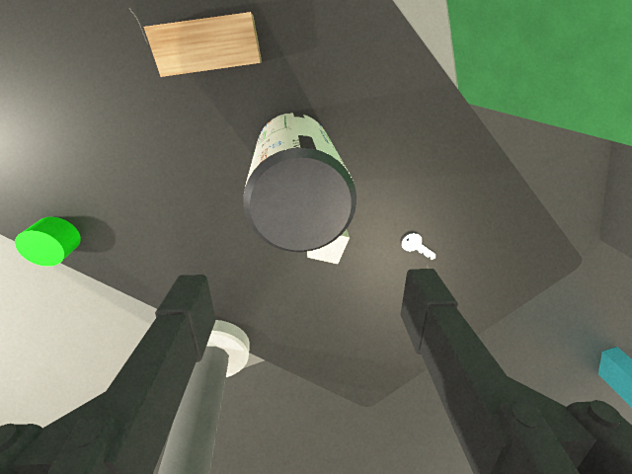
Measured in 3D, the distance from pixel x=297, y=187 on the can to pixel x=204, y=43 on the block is 13 cm.
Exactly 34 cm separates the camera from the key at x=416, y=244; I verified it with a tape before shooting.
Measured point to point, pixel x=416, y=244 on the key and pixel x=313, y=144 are 21 cm apart.
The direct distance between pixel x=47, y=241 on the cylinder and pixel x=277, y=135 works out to 24 cm.
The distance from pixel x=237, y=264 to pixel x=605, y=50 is 65 cm.
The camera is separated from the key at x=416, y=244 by 34 cm.
